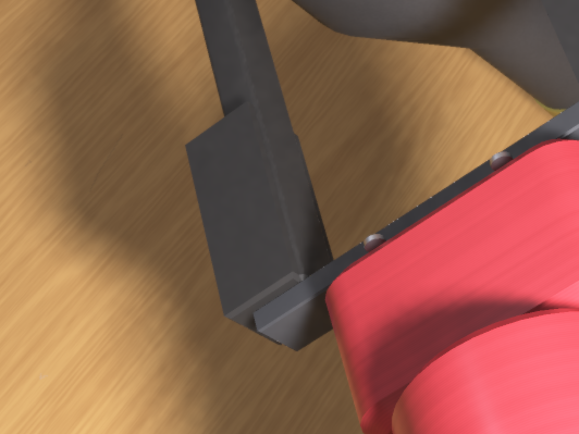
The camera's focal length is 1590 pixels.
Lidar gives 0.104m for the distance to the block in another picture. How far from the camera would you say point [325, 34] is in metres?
0.573m
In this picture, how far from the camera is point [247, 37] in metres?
0.413m
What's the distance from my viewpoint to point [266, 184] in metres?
0.377m
